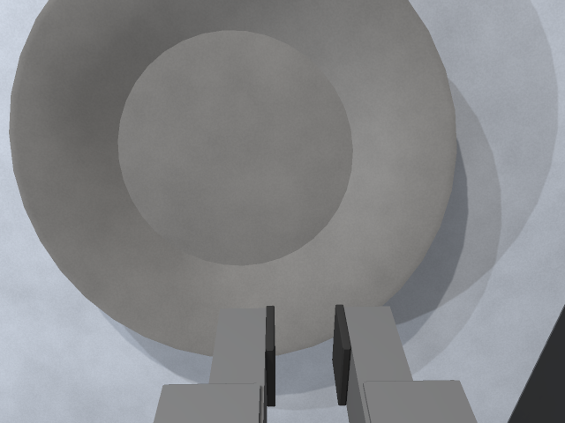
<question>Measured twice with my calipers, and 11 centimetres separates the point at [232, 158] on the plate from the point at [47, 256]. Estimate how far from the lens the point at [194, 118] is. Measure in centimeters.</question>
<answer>22</answer>
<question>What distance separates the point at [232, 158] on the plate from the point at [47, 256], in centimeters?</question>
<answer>11</answer>
